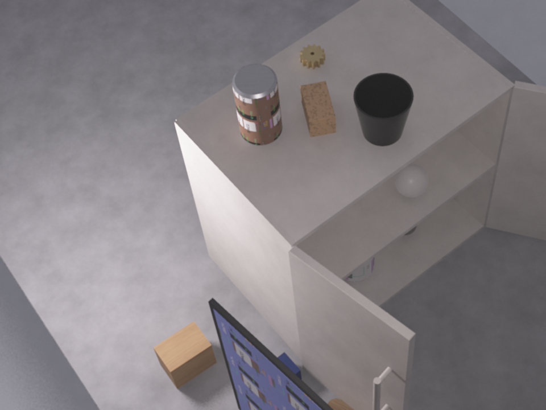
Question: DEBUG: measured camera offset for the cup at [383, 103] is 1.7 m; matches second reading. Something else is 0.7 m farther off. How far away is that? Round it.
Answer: It works out to 2.4 m.

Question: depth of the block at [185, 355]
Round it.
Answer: That's 1.9 m.

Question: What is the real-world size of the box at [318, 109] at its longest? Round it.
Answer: 0.1 m.

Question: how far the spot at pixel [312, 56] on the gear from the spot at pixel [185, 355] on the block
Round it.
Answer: 0.6 m

